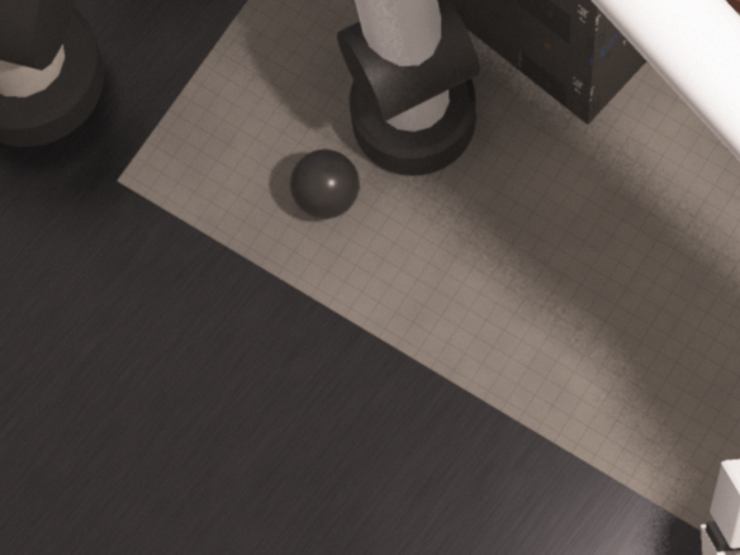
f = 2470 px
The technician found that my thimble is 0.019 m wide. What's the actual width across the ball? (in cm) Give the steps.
Depth ≈ 138.9 cm
Endpoints: (299, 208), (348, 160)
Apparent span = √((348 - 299)² + (208 - 160)²) = 69 px
Real span = depth × apparent span / focal length = 138.9 × 69 / 2470 = 3.9 cm
